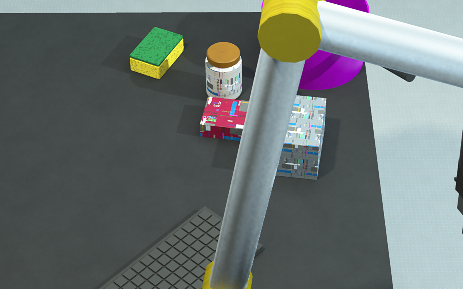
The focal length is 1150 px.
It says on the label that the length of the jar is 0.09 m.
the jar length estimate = 0.09 m
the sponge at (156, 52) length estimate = 0.09 m
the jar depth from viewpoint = 1.82 m
